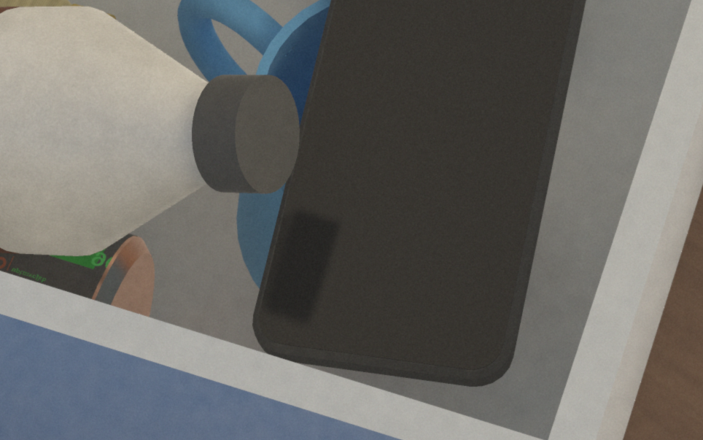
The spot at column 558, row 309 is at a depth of 0.878m.
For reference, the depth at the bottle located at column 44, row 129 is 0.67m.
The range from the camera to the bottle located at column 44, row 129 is 0.67m.
